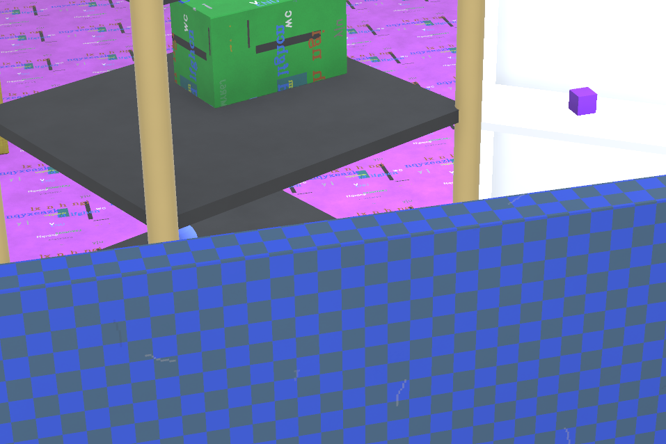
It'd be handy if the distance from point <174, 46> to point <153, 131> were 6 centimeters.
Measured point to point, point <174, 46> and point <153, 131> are 24.5 centimeters apart.
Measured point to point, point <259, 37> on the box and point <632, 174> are 179.6 centimeters apart.
